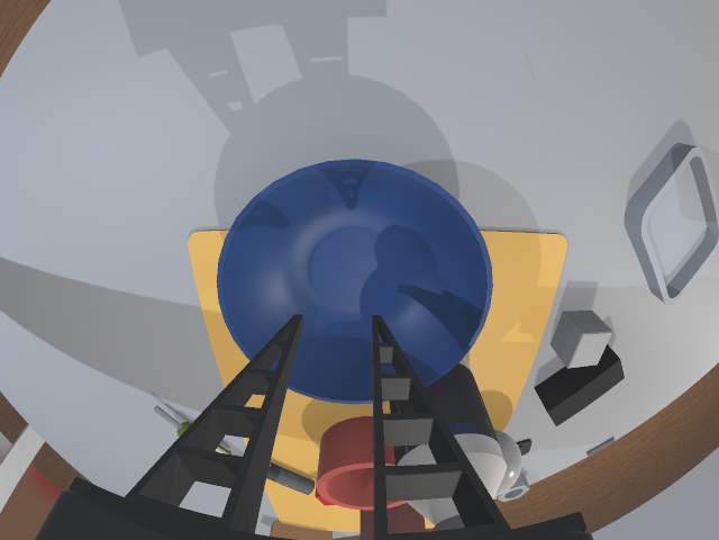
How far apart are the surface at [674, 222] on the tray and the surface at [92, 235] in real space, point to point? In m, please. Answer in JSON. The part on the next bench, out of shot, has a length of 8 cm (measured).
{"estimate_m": 0.467}
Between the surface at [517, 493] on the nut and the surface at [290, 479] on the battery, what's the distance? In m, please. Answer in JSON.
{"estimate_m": 0.279}
